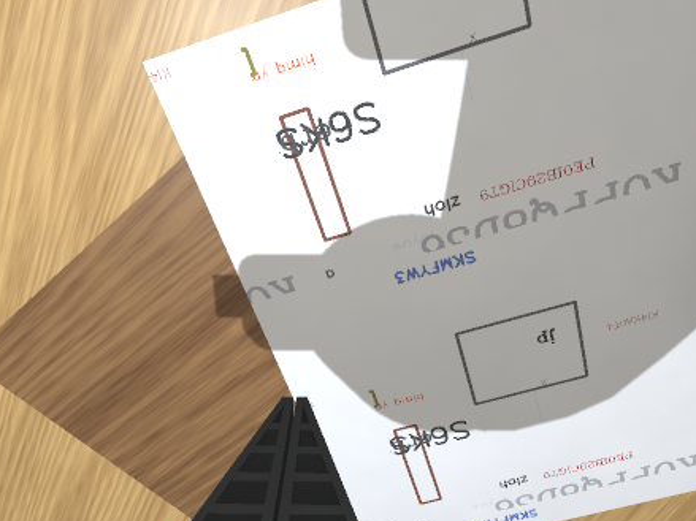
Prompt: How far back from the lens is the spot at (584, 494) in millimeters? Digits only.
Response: 290

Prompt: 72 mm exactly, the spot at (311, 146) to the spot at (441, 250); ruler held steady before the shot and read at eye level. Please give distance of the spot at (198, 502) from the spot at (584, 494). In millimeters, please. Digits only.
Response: 209

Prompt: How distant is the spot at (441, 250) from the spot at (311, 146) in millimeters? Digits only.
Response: 72

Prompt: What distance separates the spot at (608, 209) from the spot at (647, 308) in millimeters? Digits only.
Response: 56

